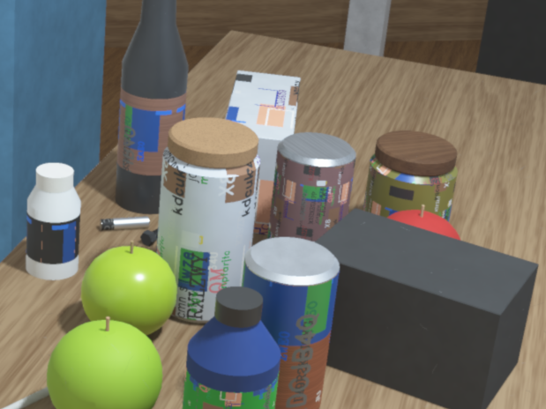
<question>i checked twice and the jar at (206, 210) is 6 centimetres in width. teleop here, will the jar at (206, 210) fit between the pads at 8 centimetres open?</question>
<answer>yep</answer>
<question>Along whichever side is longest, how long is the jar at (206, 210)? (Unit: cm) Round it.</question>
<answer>about 13 centimetres</answer>
